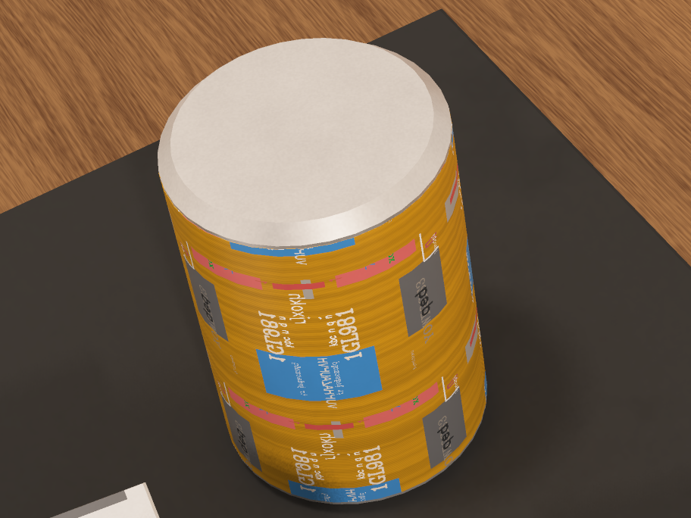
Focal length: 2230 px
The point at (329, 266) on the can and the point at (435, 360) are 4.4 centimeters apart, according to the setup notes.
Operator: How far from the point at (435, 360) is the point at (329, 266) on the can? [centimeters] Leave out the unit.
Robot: 4.4
